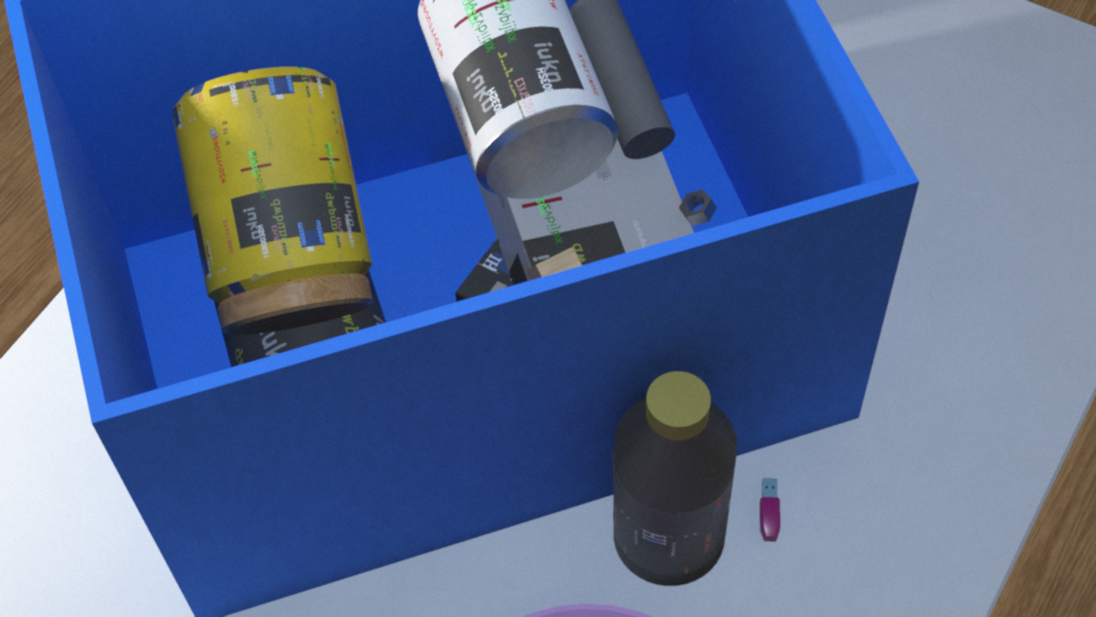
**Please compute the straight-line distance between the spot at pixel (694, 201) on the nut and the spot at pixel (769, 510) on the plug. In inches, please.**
7 in.

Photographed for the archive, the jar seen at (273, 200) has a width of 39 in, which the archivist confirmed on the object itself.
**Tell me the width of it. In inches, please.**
Roughly 3 in. The 39 in figure must have the wrong number or unit.

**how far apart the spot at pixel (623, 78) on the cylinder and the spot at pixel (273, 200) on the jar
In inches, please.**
8 in.

